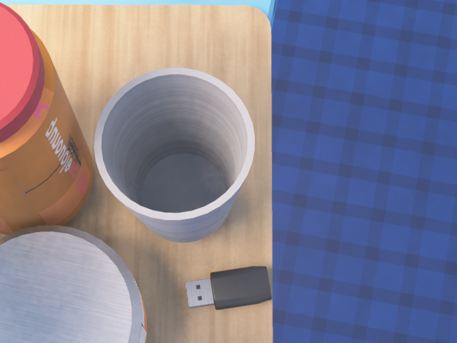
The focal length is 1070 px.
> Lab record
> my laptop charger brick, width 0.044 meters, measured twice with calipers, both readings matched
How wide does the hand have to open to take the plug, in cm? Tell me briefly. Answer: It measures about 1.7cm.
